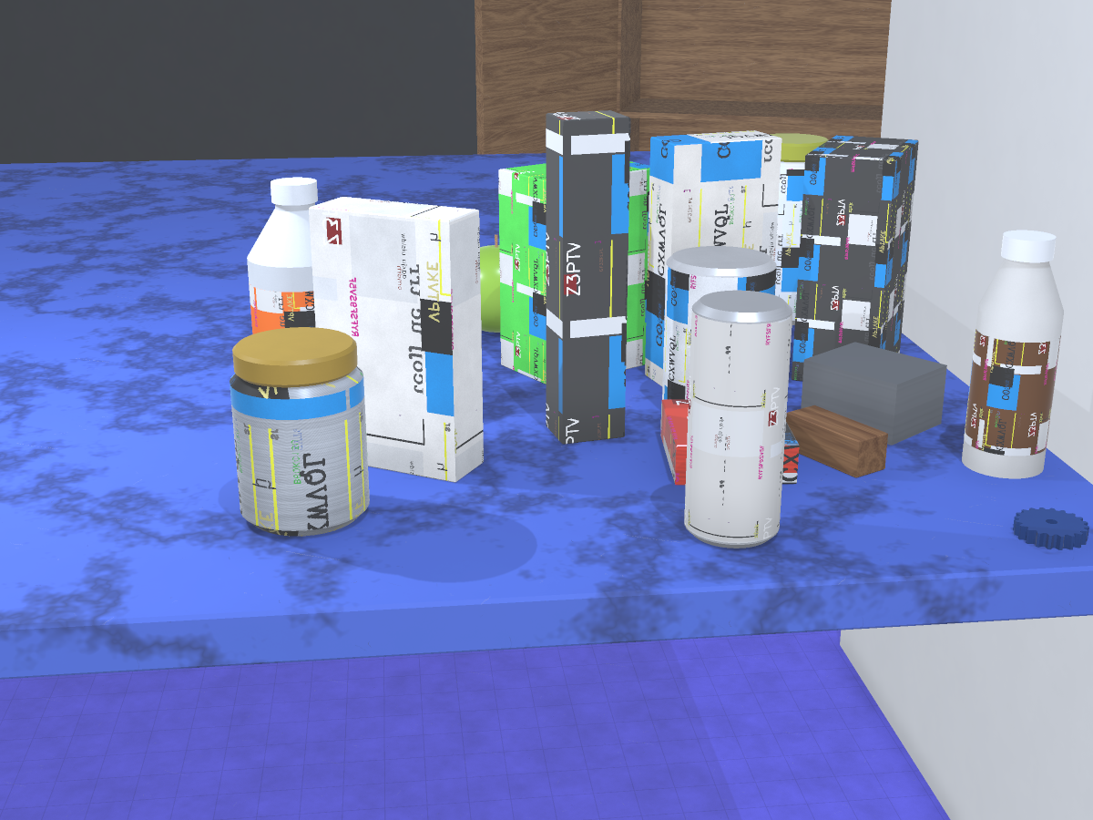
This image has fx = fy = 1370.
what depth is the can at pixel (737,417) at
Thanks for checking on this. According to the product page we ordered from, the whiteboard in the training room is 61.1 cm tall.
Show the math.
Physical size ≈ 13.9 cm
Edges: (733, 548), (742, 291)
Apparent size = √((742 - 733)² + (548 - 291)²) = 257 px
Depth = focal length · physical size / apparent size = 1370 · 13.9 / 257 = 74.1 cm
